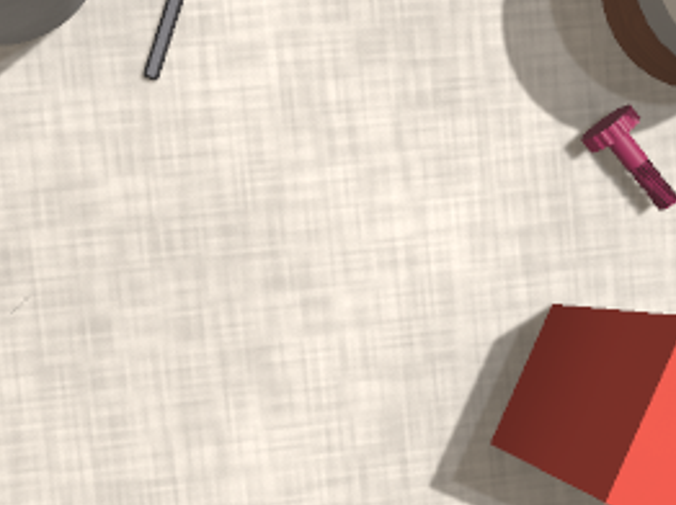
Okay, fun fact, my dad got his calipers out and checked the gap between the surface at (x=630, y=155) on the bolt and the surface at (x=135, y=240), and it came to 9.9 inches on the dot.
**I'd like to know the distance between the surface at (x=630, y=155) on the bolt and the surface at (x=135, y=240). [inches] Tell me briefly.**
9.9 inches

